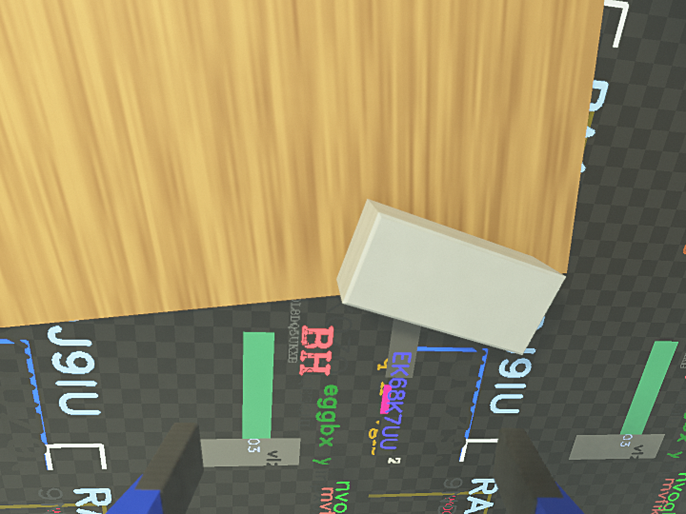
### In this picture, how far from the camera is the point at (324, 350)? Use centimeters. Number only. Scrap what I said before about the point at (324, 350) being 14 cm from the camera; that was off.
19.5

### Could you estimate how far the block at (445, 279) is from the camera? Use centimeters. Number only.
15.7

